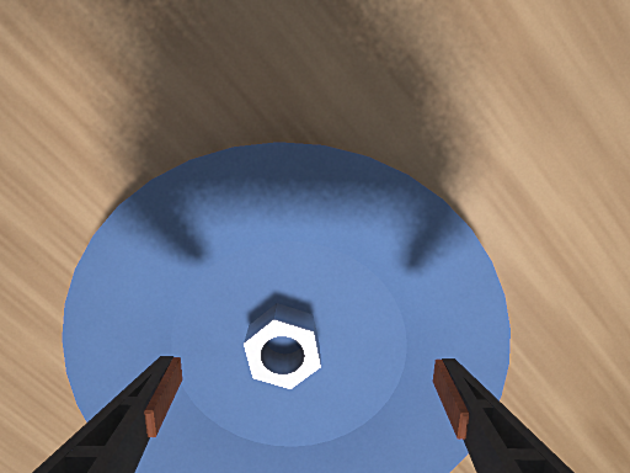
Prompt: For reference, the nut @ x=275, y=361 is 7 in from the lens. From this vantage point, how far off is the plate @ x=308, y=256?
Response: roughly 7 in

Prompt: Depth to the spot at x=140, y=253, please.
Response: roughly 6 in

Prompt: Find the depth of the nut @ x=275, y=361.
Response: 7 in

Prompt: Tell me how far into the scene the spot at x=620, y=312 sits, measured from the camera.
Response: roughly 7 in

